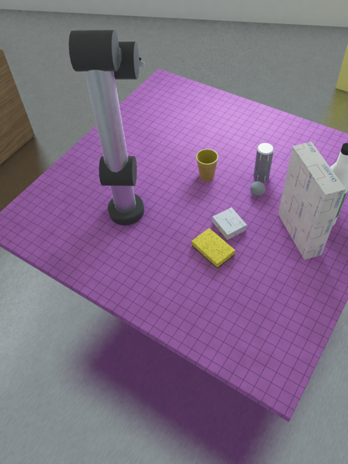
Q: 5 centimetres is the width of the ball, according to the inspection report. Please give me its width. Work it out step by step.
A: Actual size = 5.0 cm, as given
Answer: 5.0 cm
